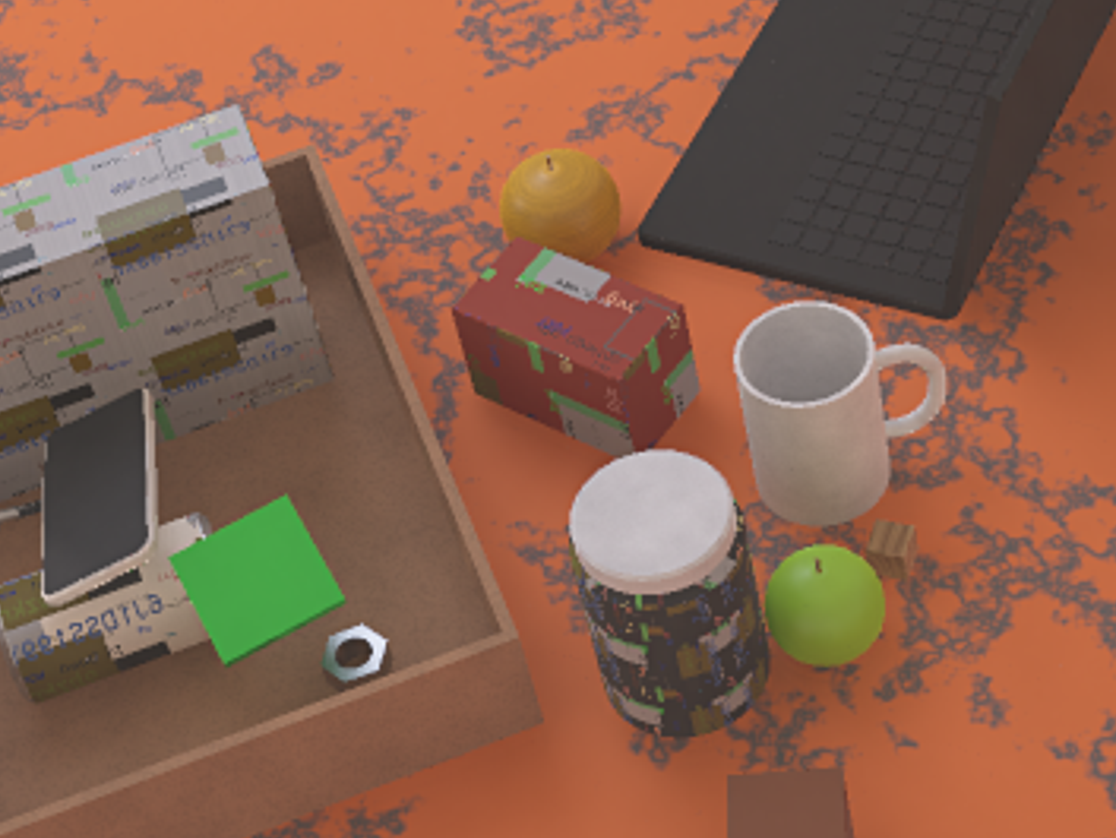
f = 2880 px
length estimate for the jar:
15 cm
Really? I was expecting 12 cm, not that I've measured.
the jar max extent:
15 cm
